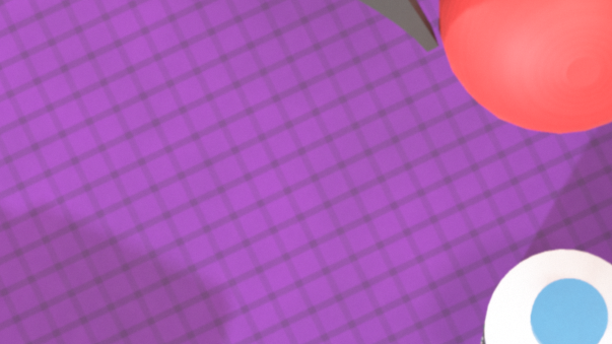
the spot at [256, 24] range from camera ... 1.76 meters
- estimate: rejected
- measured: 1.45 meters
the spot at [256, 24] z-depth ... 1.45 meters
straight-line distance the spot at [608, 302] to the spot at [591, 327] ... 0.02 meters
